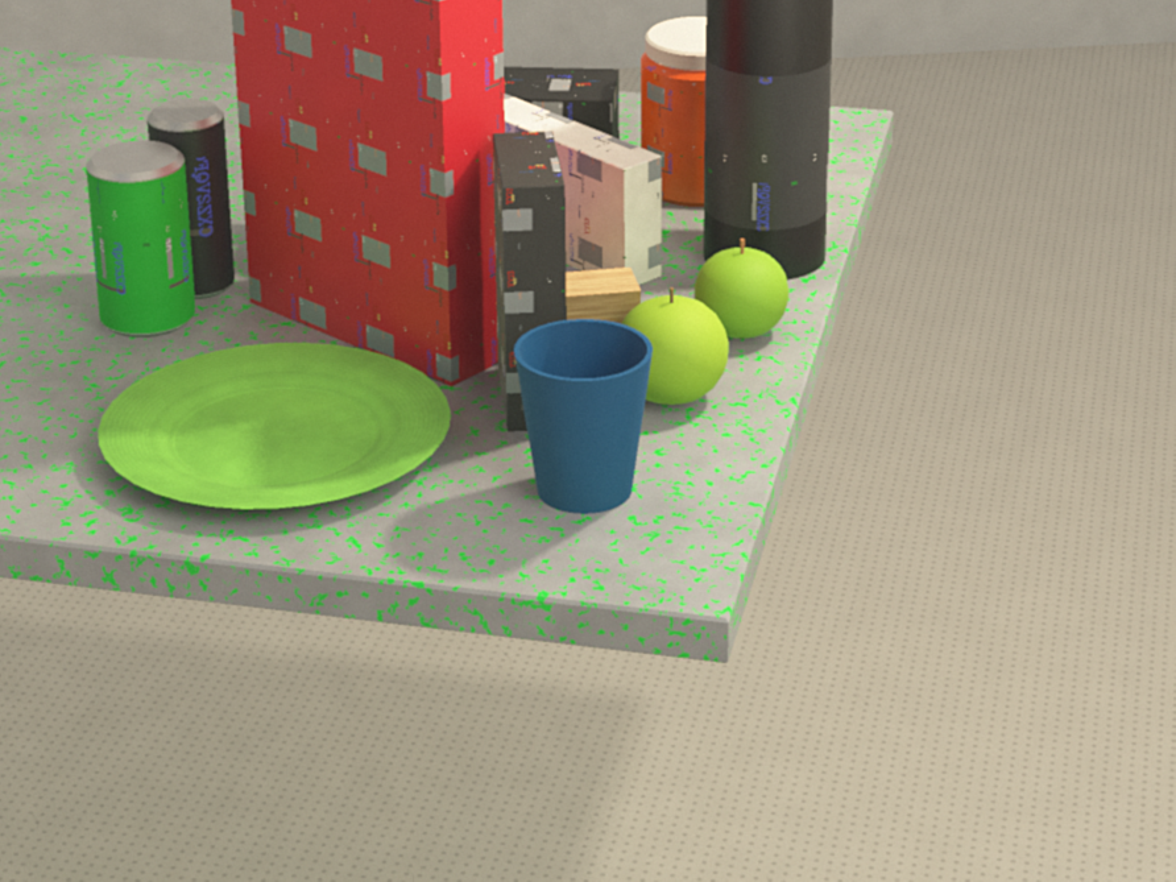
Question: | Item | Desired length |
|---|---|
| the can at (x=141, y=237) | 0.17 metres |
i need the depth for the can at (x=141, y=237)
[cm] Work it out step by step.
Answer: Real span ≈ 13.4 cm
Opposite edges: (133, 141), (150, 336)
Span in pixels = sqrt((150 - 133)^2 + (336 - 141)^2) = 196 px
Focal length ≈ 2730 px
Distance from the camera = focal length * real span / span in pixels = 2730 * 13.4 / 196 = 186.6 cm
